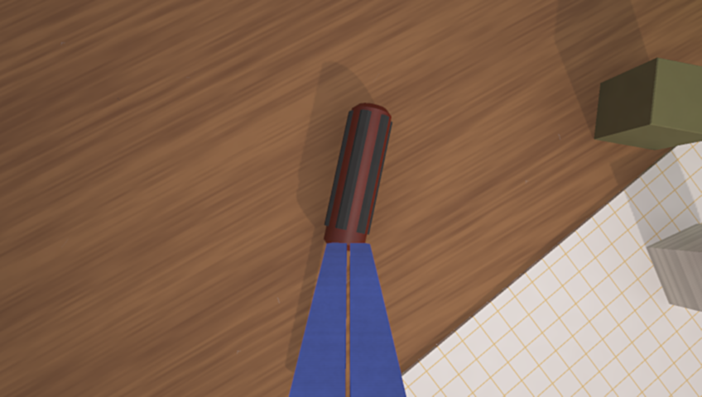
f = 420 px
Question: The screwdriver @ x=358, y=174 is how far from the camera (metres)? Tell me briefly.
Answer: The range from the camera to the screwdriver @ x=358, y=174 is 0.211 meters.

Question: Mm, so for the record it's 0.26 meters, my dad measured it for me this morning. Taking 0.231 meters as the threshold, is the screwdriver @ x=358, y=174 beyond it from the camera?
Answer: Yes

